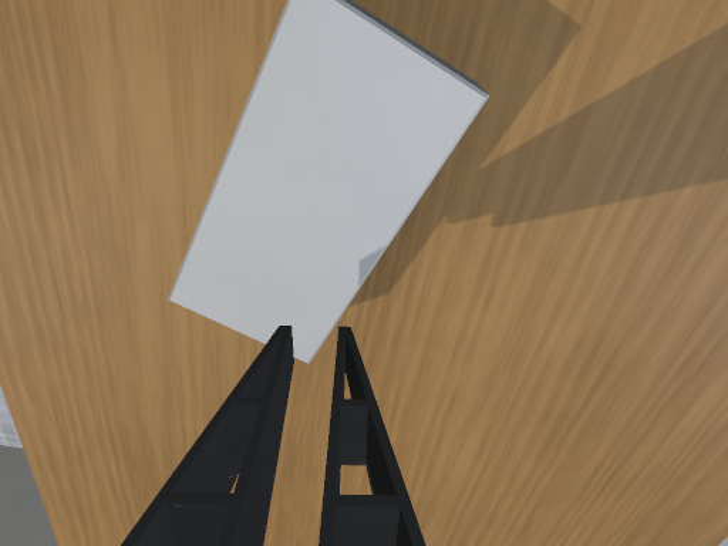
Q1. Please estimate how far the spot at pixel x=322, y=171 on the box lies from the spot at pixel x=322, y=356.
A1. Somewhere around 84 mm.

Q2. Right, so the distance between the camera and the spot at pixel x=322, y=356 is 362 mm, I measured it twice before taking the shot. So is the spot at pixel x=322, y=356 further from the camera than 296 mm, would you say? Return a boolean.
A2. True

